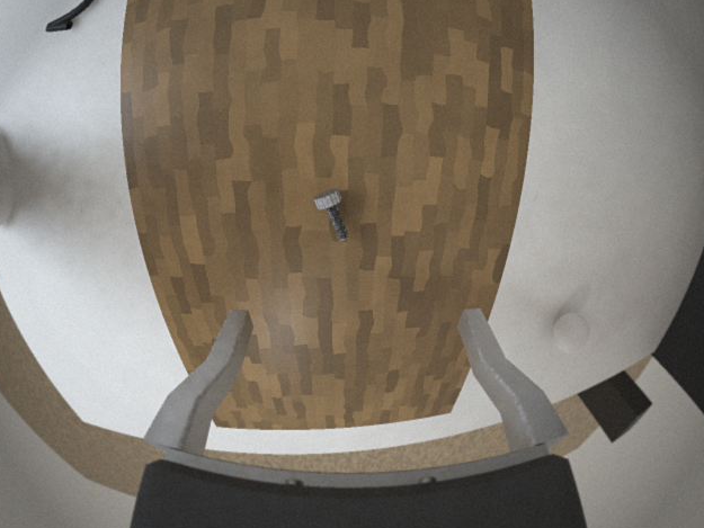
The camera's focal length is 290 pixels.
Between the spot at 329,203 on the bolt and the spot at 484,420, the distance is 0.334 m.
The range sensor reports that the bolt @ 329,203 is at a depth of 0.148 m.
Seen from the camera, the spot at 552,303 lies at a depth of 0.227 m.
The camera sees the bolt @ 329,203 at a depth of 0.148 m.
